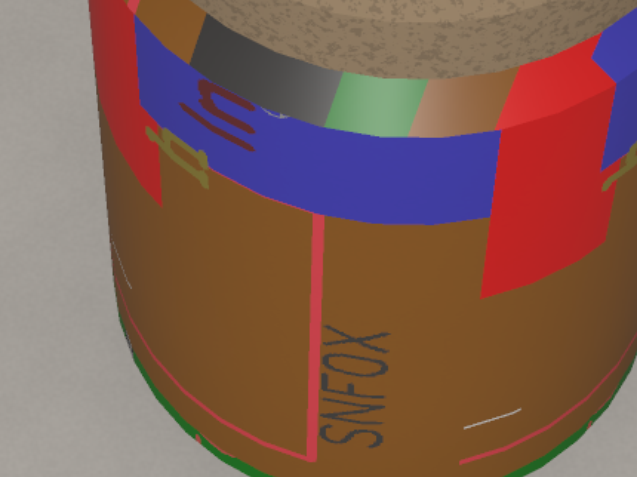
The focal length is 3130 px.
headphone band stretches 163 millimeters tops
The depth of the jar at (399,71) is 334 millimeters.
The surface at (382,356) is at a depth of 385 millimeters.
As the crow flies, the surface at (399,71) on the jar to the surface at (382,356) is 60 millimeters.
